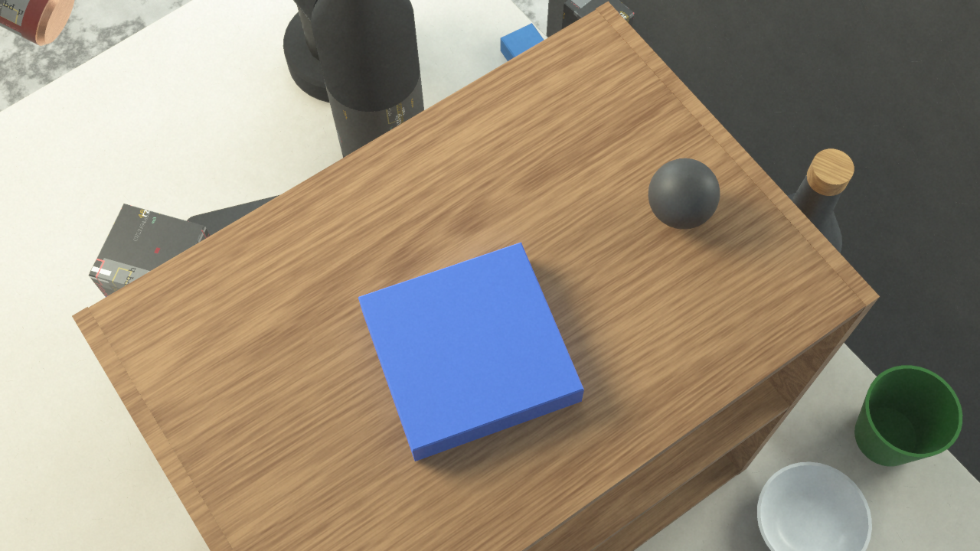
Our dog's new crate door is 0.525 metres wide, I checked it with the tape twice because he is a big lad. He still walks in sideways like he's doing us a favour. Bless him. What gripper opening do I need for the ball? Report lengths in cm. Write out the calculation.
Depth ≈ 67.1 cm
Edges: (658, 219), (709, 168)
Apparent size = √((709 - 658)² + (219 - 168)²) = 72 px
Focal length ≈ 1130 px
Real size = depth · apparent size / focal length = 67.1 · 72 / 1130 = 4.3 cm
